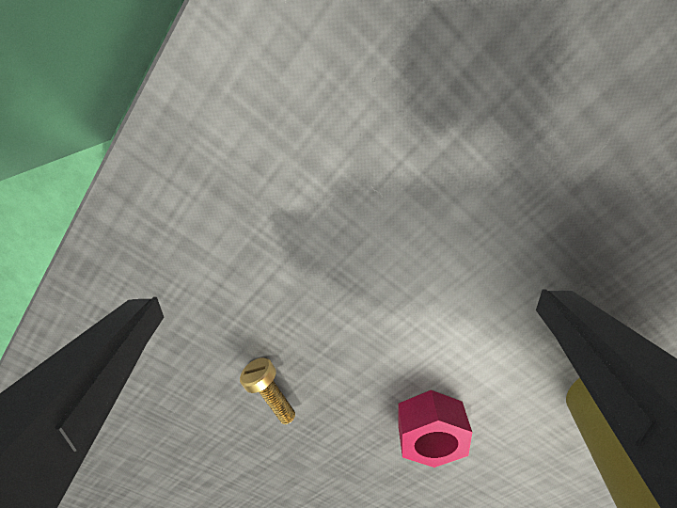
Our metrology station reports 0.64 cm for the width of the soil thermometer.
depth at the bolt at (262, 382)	19 cm
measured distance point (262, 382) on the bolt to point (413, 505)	18 cm
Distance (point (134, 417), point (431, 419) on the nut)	19 cm
